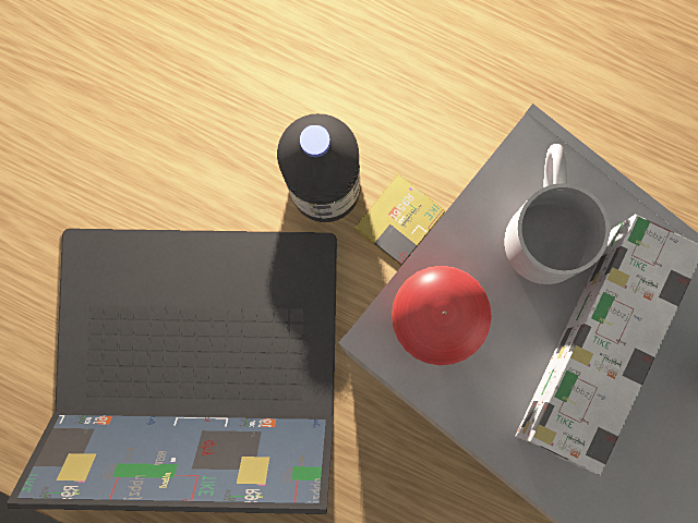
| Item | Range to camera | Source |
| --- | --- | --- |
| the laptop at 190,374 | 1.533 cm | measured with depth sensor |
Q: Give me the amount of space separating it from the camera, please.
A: 1.533 cm can't be right. It looks like about 1.533 m.
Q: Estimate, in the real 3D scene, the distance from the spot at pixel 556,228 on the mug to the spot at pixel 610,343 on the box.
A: 0.132 m.
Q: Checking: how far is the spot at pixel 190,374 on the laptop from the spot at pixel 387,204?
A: 0.32 m.
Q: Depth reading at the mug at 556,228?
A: 0.998 m.
